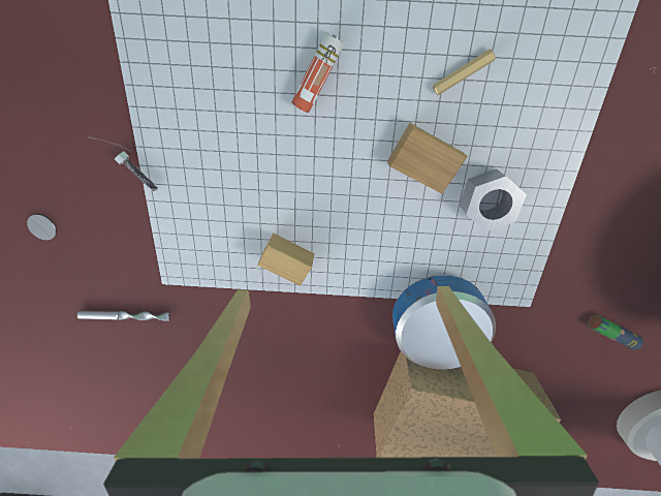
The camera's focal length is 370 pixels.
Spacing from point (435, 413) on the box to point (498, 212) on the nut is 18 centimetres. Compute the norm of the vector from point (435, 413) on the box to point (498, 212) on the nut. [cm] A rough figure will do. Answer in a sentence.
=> In the real scene, point (435, 413) on the box and point (498, 212) on the nut are separated by 18 centimetres, point to point.
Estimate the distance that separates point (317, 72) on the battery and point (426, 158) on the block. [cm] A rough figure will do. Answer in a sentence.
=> Going straight from point (317, 72) on the battery to point (426, 158) on the block covers 9 centimetres.
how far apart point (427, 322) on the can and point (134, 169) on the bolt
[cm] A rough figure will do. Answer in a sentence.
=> The vector from point (427, 322) on the can to point (134, 169) on the bolt has a length of 26 centimetres.
